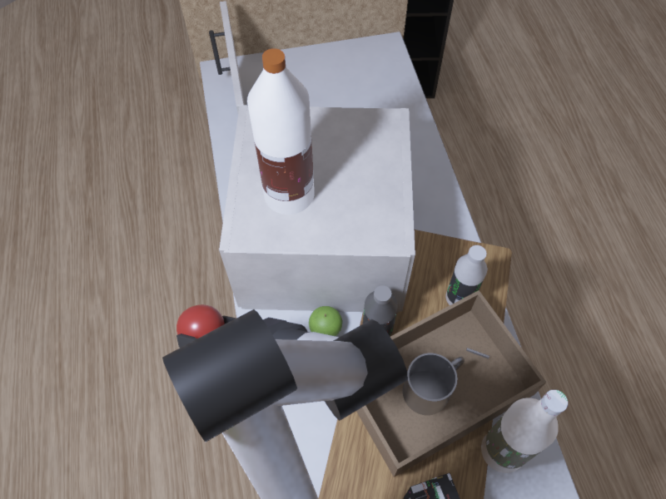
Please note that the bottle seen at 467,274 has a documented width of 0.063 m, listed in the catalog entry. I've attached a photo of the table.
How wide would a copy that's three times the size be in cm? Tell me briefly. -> It works out to 18.9 cm.
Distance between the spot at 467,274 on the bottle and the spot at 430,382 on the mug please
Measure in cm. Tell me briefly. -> I get 24.5 cm.
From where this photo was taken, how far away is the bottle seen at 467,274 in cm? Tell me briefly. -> It's 128.1 cm away.
